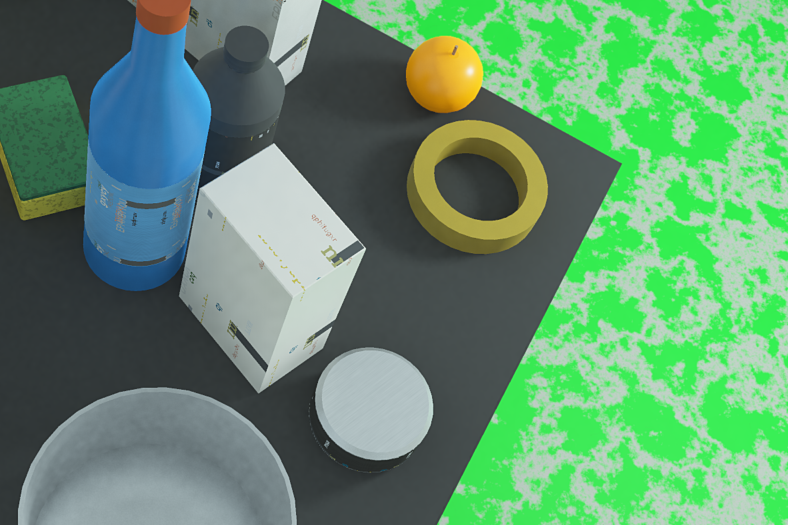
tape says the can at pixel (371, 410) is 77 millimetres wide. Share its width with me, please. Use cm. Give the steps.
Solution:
Physical span ≈ 7.7 cm, as given
No estimate is needed, so the answer is 7.7 cm.
